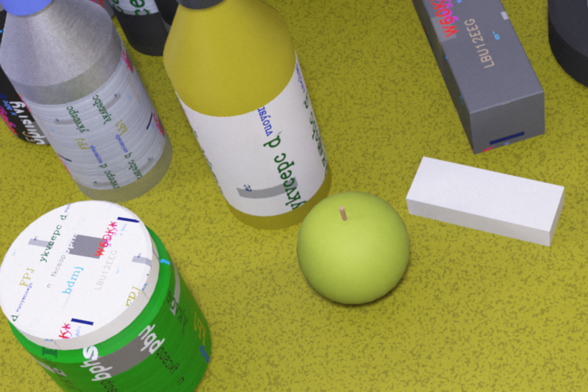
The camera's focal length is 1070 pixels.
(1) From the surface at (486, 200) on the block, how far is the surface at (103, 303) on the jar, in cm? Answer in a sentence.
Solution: I get 22.1 centimetres.
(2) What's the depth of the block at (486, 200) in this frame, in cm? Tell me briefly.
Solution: Somewhere near 59.6 centimetres.
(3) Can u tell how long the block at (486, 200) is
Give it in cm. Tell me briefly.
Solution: 8.5 centimetres, roughly.
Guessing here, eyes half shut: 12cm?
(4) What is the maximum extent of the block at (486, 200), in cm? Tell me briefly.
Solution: Maybe 8.5 centimetres.
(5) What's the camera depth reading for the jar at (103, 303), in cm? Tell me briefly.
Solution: Approximately 49.5 centimetres.
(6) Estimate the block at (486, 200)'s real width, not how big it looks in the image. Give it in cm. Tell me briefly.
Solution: 3.4 centimetres wide.
